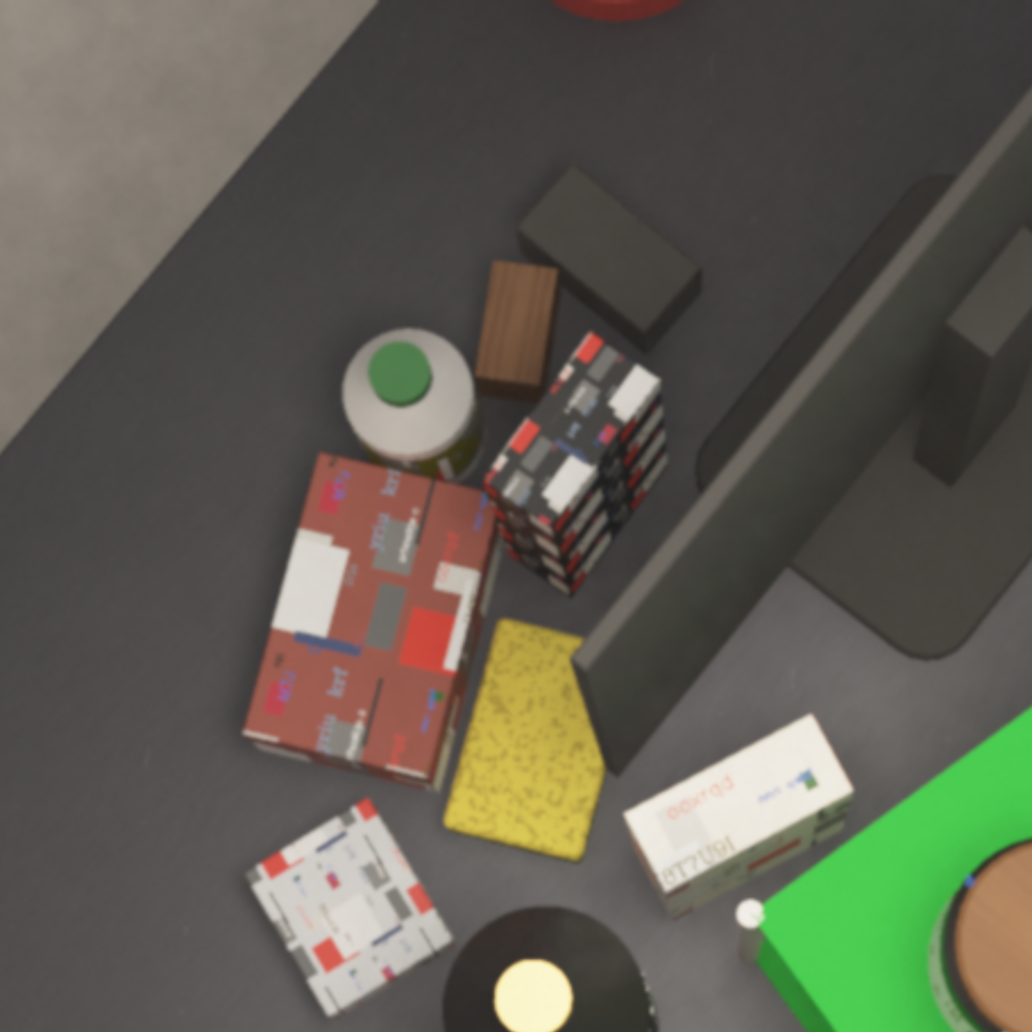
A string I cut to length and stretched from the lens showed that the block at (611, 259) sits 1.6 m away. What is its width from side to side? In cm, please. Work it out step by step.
Depth = 160.0 cm (as stated)
Edge pixels: (576, 298), (641, 219)
Size in the image = sqrt((641 - 576)^2 + (298 - 219)^2) = 102 px
Focal length: about 3200 px
Actual size = depth * size in the image / focal length = 160.0 * 102 / 3200 = 5.1 cm
